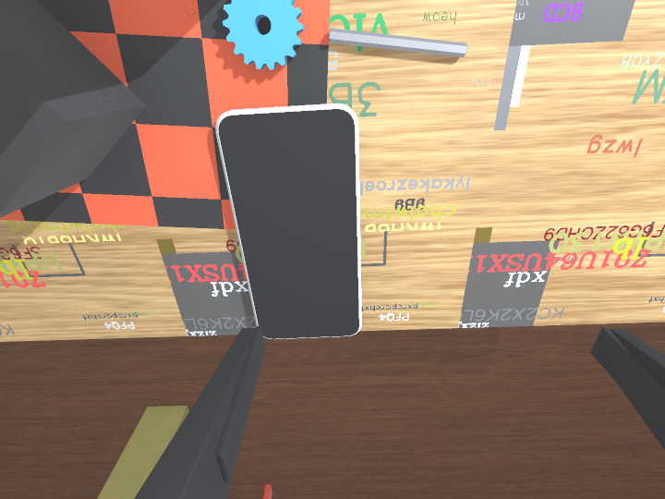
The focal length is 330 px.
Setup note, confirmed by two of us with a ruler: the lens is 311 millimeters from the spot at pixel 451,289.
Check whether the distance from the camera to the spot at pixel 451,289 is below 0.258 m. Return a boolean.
false

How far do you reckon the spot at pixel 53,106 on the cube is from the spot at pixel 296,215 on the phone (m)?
0.154

